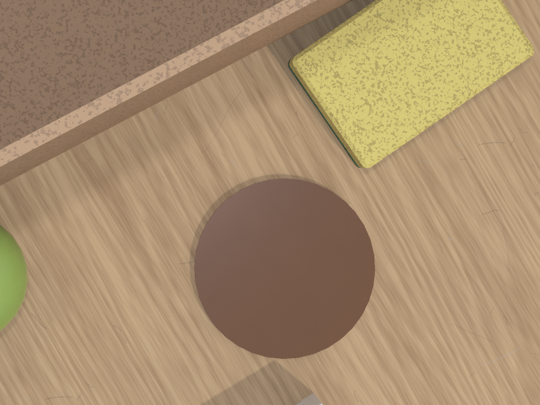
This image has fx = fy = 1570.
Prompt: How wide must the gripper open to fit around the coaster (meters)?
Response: 0.09 metres

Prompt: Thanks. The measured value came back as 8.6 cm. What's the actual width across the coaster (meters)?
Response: 0.086 metres

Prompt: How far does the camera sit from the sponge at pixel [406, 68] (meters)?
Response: 0.73 metres

